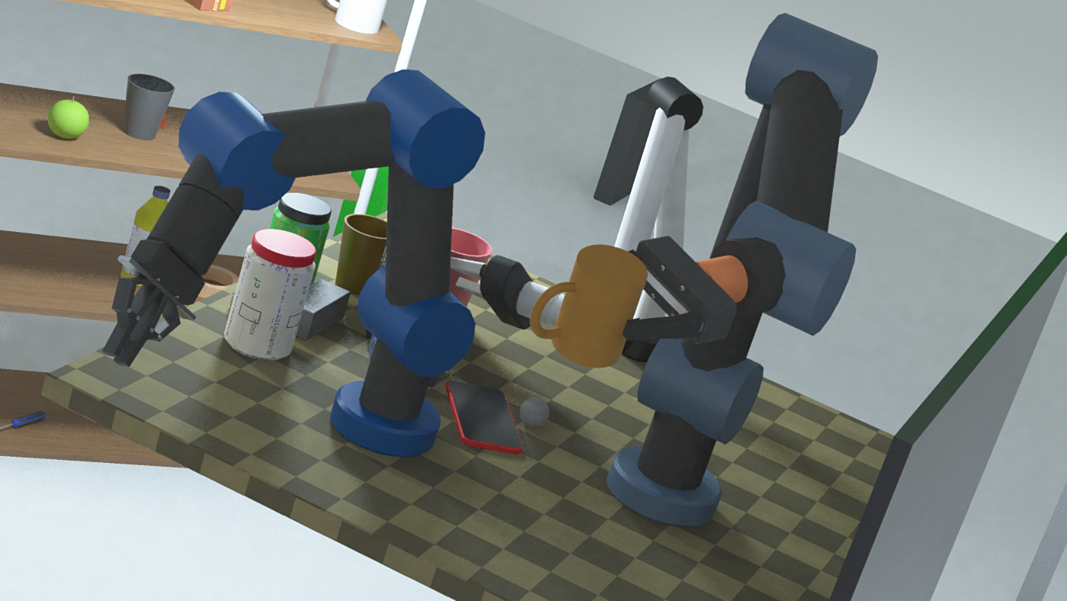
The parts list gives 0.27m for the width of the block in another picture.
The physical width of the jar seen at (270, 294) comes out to 0.08m.
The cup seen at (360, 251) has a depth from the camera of 3.08m.
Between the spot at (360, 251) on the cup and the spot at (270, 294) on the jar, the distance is 0.29m.
